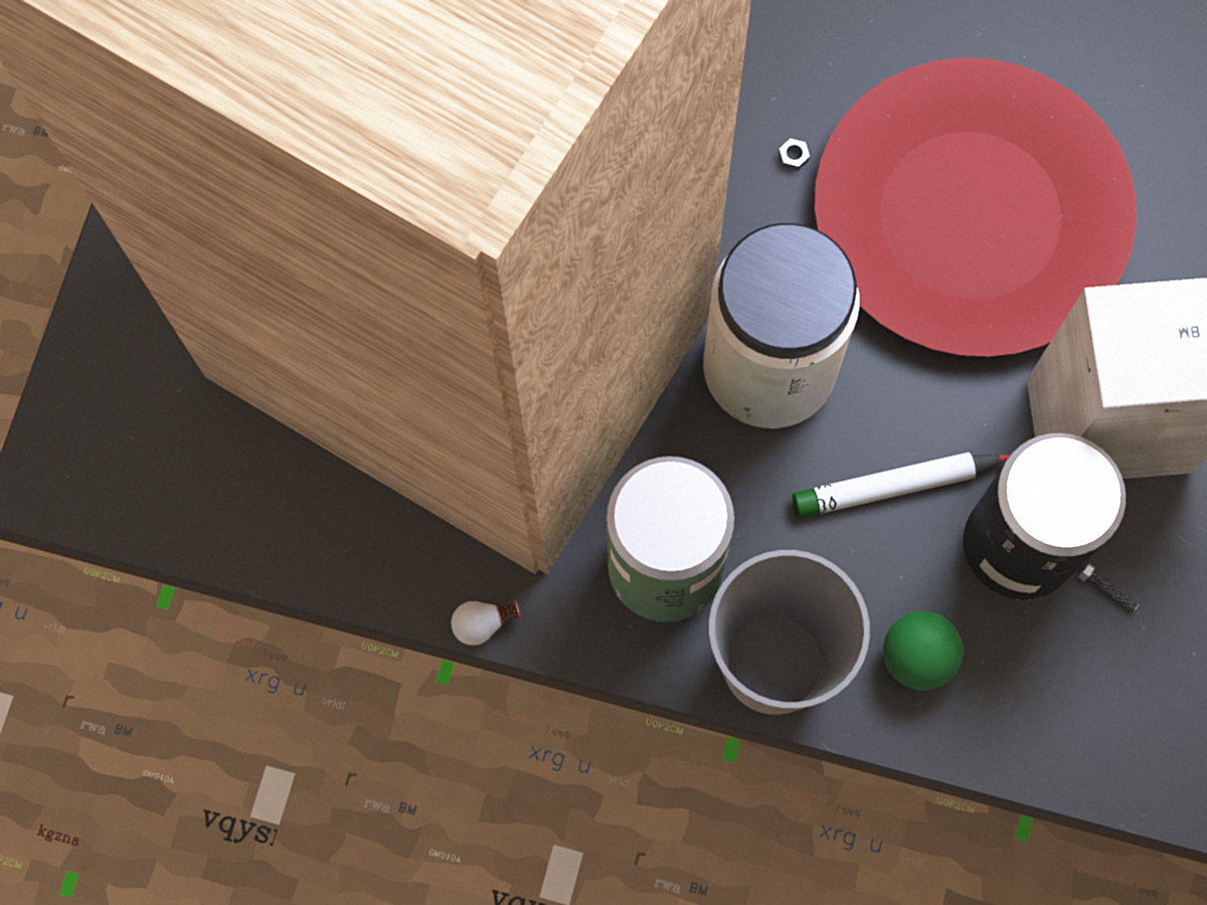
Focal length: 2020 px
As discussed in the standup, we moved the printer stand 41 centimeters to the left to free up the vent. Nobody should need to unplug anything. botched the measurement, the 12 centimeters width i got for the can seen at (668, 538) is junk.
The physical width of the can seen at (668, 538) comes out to 6.3 centimeters.
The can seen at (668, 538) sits 104.4 centimeters from the camera.
